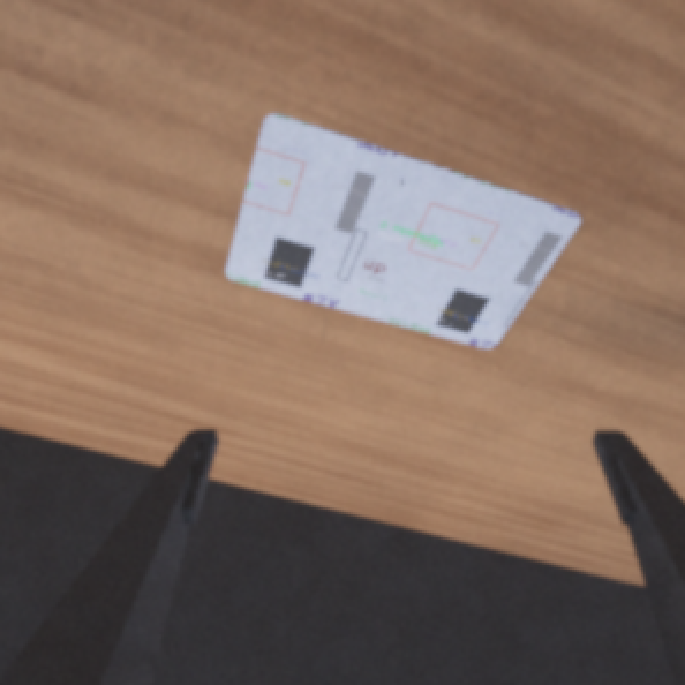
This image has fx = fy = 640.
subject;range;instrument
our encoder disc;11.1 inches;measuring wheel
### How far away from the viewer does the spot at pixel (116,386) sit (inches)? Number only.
8.8

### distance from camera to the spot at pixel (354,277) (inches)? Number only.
7.2

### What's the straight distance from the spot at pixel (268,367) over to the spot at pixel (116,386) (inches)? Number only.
2.1

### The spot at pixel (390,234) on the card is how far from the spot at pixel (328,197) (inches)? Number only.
0.8

